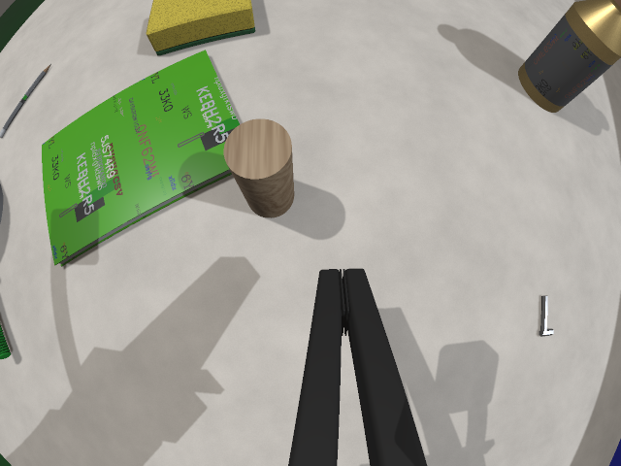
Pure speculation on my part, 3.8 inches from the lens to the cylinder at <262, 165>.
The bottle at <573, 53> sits 6.7 inches from the camera.
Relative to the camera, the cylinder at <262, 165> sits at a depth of 5.6 inches.
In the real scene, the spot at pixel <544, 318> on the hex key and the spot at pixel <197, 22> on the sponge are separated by 15.8 inches, point to point.
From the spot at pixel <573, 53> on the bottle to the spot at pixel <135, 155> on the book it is 15.7 inches.
